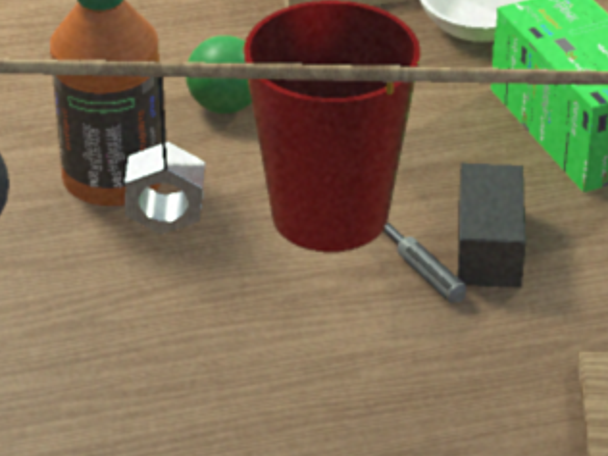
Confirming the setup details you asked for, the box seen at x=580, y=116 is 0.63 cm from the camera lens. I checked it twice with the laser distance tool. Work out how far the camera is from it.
I think there's been a mix-up: it looks like 127.8 cm, not 0.63 cm.
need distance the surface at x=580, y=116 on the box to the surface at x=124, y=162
about 29.2 cm
